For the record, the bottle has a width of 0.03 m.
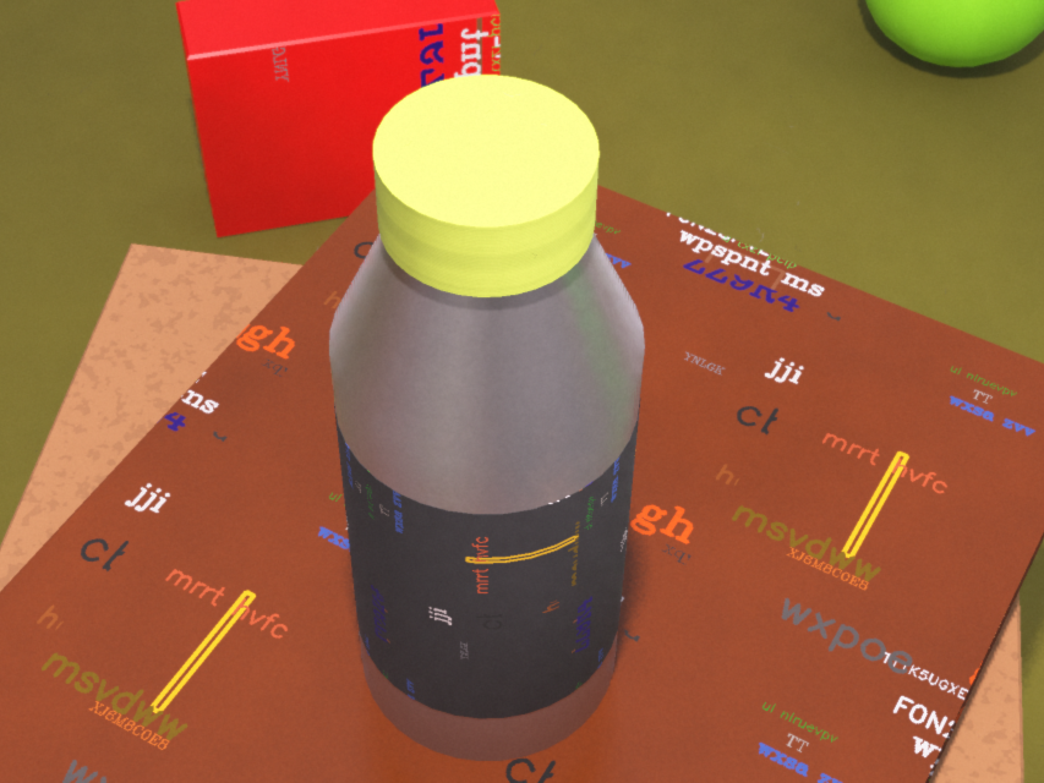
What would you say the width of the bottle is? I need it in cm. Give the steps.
True span = 3.0 cm (given)
So the width is 3.0 cm.
